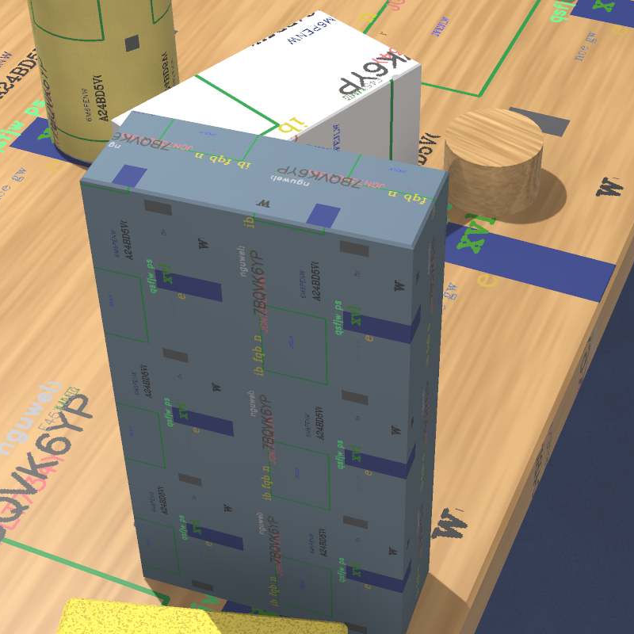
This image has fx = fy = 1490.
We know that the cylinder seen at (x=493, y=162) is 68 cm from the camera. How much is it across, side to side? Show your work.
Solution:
Depth = 68.0 cm, as given
Edge pixels: (443, 160), (540, 164)
Apparent size = √((540 − 443)² + (164 − 160)²) = 97 px
True size = depth × apparent size / focal length = 68.0 × 97 / 1490 = 4.4 cm
